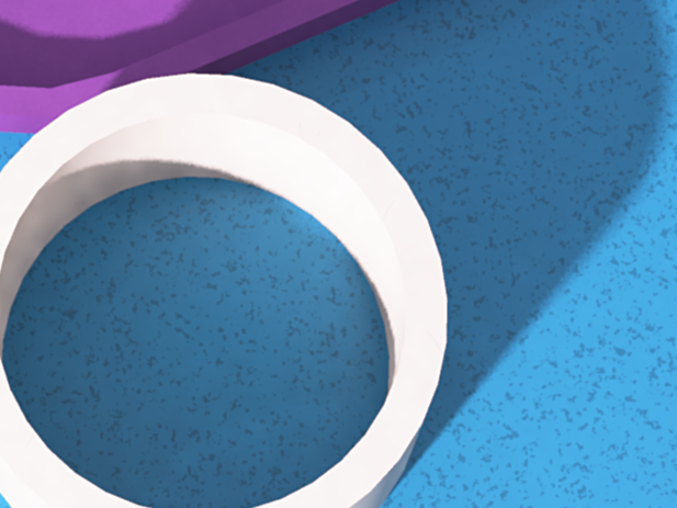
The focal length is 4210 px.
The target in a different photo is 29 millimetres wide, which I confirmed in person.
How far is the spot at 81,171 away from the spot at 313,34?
66 millimetres
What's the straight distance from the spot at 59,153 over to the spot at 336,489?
81 millimetres
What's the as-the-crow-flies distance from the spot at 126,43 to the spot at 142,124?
52 millimetres
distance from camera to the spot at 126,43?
835 millimetres
